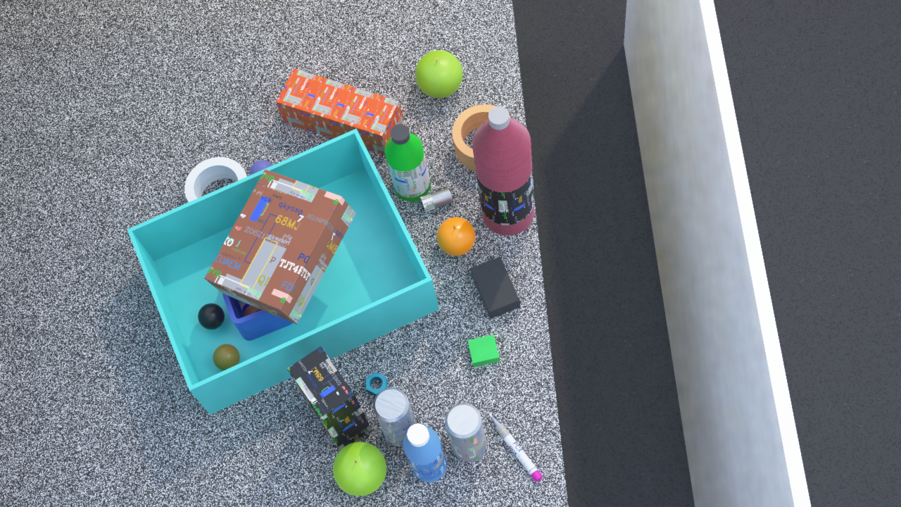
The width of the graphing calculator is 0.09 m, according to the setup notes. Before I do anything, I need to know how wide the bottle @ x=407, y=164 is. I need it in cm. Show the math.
Depth ≈ 202.2 cm
Opposite edges: (388, 166), (425, 158)
Size in pixels = √((425 - 388)² + (166 - 158)²) = 38 px
Focal length ≈ 1260 px
Actual size = depth × size in pixels / focal length = 202.2 × 38 / 1260 = 6.1 cm
